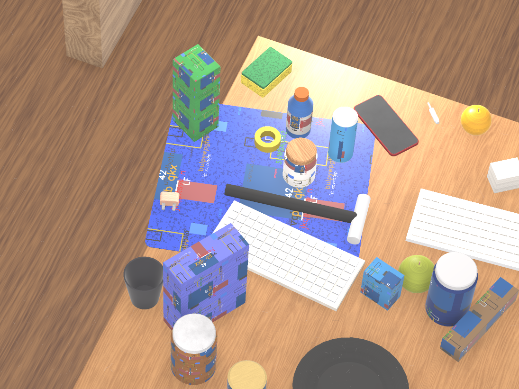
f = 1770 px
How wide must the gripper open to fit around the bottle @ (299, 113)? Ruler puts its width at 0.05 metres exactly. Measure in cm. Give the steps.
Actual size = 5.0 cm (as stated)
No estimate is needed, so the answer is 5.0 cm.
